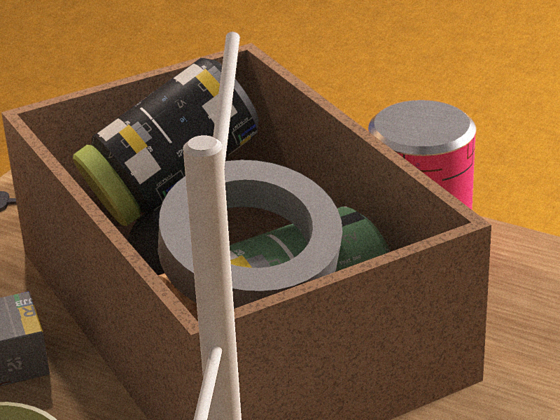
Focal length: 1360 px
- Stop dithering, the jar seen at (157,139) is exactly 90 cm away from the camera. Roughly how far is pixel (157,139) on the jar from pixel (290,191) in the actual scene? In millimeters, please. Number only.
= 105
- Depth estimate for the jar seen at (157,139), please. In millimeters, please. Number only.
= 900
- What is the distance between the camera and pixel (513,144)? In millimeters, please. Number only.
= 2444
